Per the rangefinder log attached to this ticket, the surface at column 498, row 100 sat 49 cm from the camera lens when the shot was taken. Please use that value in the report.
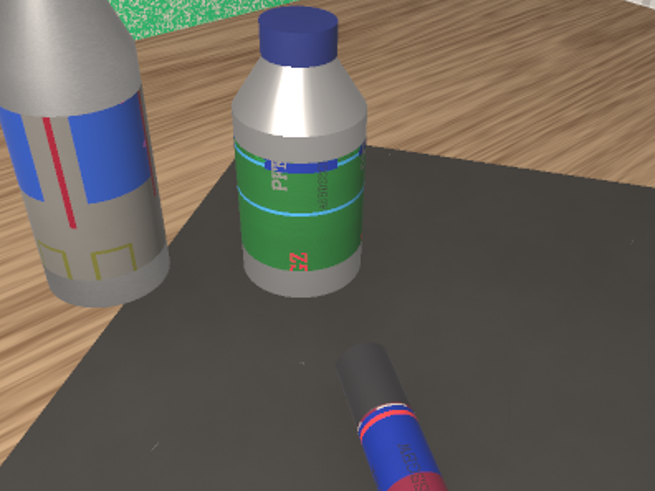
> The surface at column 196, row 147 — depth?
42.9 cm.
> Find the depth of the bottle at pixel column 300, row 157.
27.7 cm.
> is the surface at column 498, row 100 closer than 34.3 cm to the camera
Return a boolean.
False
